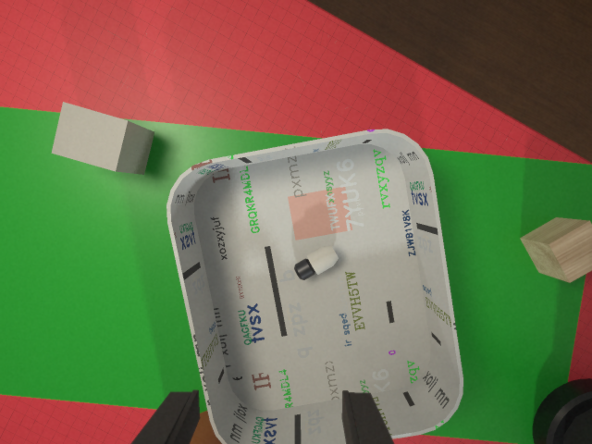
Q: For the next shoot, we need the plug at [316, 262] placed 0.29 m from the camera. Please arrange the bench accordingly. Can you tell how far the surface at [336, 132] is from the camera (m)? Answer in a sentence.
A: The surface at [336, 132] has a depth from the camera of 0.28 m.
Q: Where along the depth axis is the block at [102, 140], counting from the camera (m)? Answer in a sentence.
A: In camera coordinates, the block at [102, 140] has a depth of 0.24 m.
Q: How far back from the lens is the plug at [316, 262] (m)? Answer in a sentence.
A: The plug at [316, 262] has a depth from the camera of 0.27 m.
